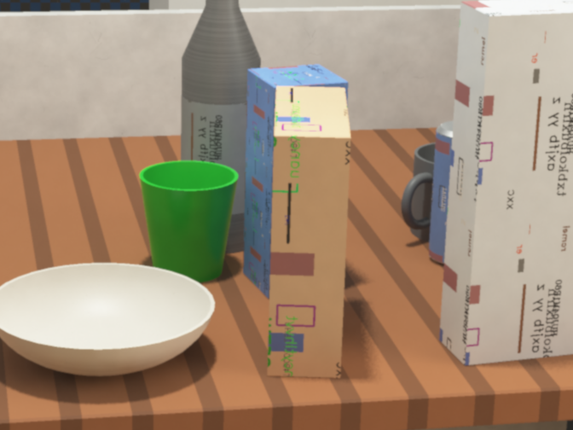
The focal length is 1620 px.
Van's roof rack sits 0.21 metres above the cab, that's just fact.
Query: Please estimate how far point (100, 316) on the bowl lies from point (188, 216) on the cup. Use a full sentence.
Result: As the crow flies, point (100, 316) on the bowl to point (188, 216) on the cup is 0.13 metres.
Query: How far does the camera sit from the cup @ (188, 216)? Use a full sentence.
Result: The z-distance from the camera to the cup @ (188, 216) is 1.47 metres.
